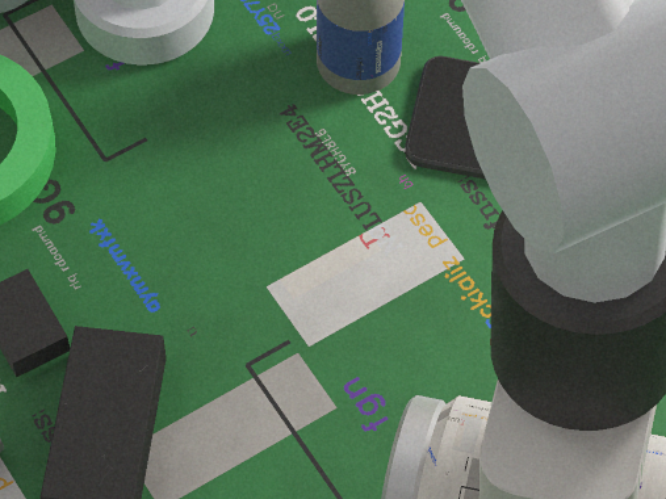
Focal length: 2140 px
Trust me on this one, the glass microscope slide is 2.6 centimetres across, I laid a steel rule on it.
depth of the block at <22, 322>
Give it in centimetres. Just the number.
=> 116.1
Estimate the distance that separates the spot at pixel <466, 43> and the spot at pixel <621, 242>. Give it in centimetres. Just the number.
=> 60.1
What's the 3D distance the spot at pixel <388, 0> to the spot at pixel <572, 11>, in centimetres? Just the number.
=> 54.5
